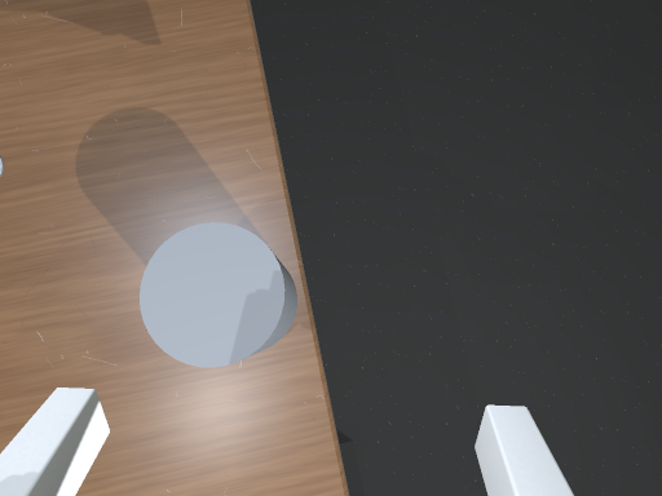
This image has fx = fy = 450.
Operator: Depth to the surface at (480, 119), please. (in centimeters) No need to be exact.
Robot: 122
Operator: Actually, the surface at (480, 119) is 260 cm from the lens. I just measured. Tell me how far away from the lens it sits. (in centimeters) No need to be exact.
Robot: 260
